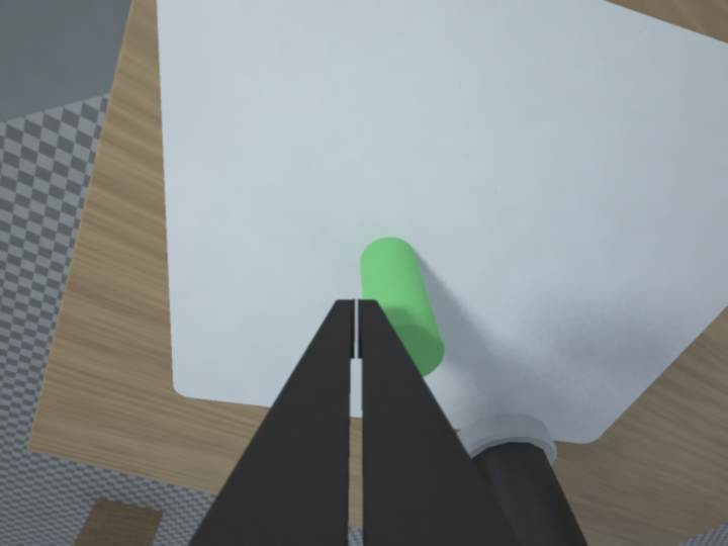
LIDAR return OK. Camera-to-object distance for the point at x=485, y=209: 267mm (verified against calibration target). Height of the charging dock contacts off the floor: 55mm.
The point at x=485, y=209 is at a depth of 267mm.
